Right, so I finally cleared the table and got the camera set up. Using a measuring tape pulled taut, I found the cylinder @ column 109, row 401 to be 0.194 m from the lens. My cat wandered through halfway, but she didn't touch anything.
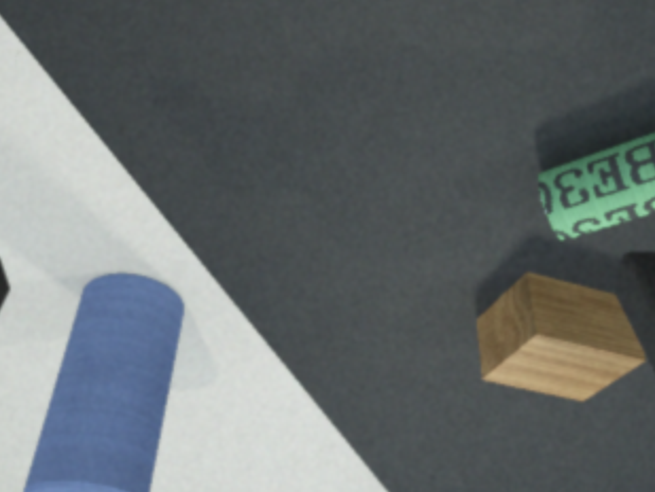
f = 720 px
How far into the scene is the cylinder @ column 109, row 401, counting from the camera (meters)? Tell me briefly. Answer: The depth is 0.194 m.
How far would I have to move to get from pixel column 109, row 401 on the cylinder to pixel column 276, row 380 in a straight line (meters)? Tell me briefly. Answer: It comes to 0.089 m.
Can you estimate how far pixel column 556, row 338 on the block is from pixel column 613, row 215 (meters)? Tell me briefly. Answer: I get 0.049 m.
